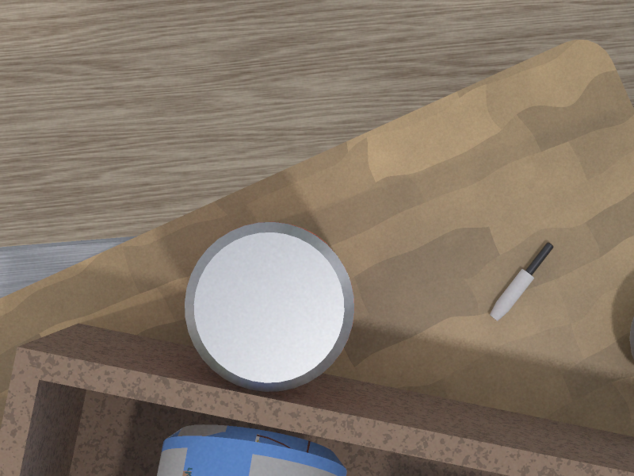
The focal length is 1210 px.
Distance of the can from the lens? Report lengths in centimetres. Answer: roughly 46.6 centimeters
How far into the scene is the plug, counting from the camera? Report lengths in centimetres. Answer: roughly 58 centimeters
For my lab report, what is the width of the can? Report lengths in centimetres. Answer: roughly 6.5 centimeters
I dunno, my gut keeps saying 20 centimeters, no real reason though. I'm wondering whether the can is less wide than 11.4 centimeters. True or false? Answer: true
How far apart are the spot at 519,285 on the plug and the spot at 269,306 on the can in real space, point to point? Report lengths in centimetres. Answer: roughly 16.3 centimeters
